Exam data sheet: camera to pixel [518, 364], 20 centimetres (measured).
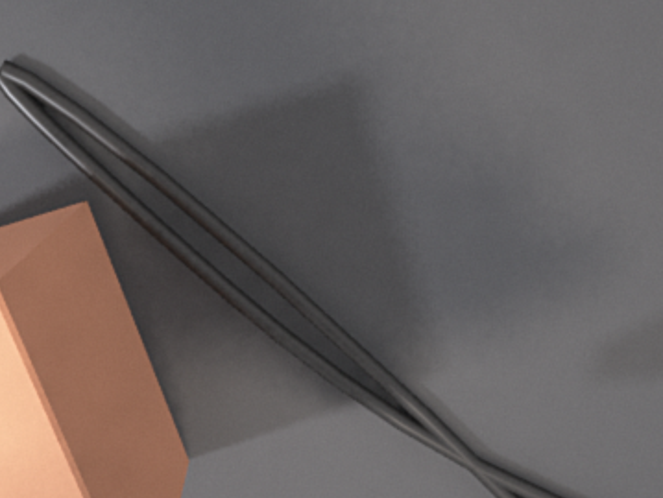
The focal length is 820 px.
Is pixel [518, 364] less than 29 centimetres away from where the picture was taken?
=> Yes
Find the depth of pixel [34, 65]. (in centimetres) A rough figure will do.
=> The camera is 18 centimetres from pixel [34, 65].
